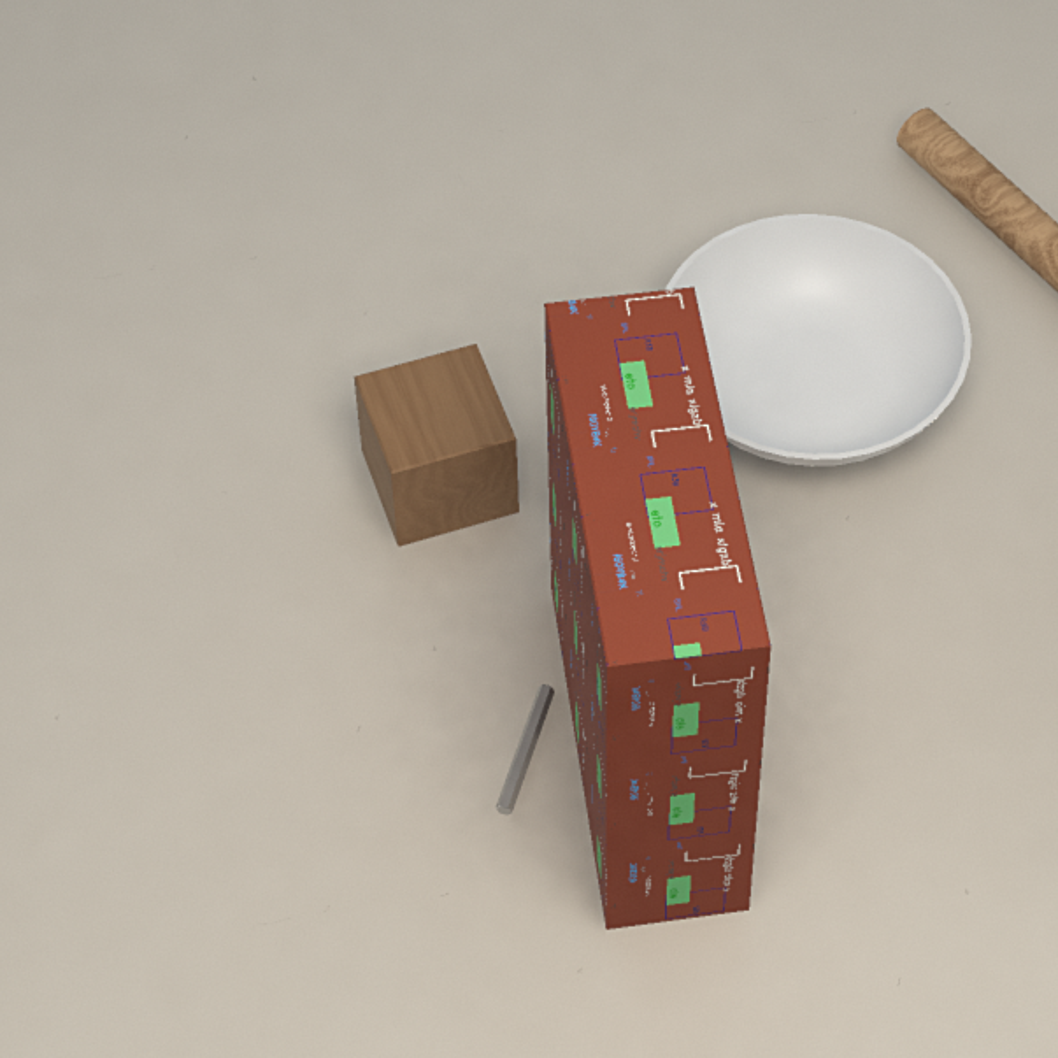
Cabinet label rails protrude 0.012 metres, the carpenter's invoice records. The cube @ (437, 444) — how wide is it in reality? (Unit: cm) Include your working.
Depth ~ 129.1 cm
Edge pixels: (367, 464), (509, 423)
Size in pixels = sqrt((509 - 367)**2 + (464 - 423)**2) = 148 px
Focal length ~ 2920 px
Actual size = depth * size in pixels / focal length = 129.1 * 148 / 2920 = 6.5 cm
